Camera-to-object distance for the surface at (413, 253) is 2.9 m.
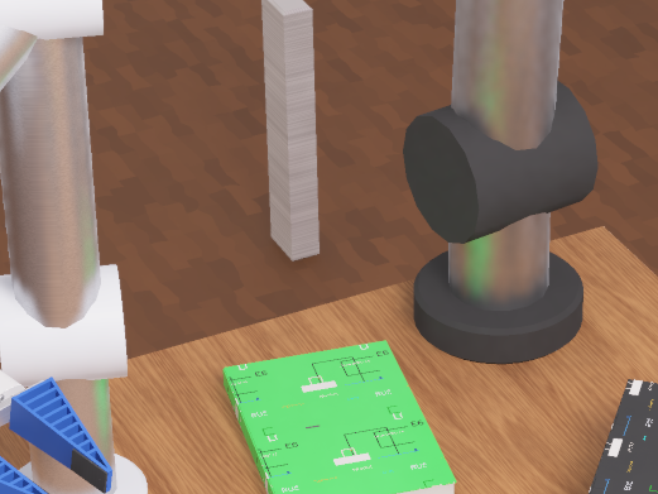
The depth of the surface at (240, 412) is 1.59 m.
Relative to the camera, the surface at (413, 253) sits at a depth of 2.9 m.
